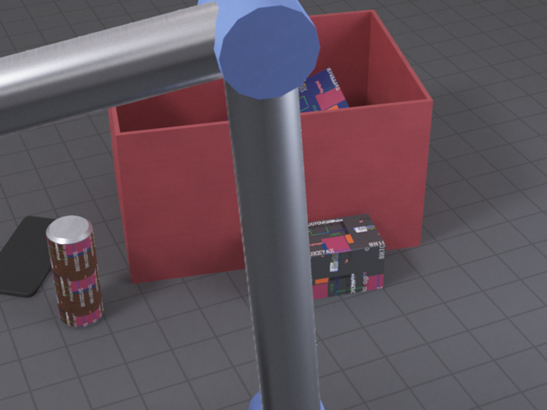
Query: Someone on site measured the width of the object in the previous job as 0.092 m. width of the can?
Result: Just about 0.05 m.
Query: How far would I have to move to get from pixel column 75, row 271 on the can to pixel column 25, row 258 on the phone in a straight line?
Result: About 0.18 m apart.
